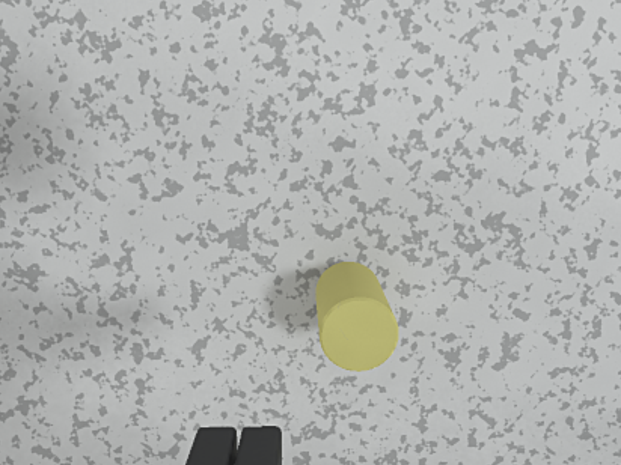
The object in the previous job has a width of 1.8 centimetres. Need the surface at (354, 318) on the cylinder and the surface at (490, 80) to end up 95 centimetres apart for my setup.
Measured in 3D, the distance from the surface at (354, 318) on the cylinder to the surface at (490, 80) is 11 centimetres.
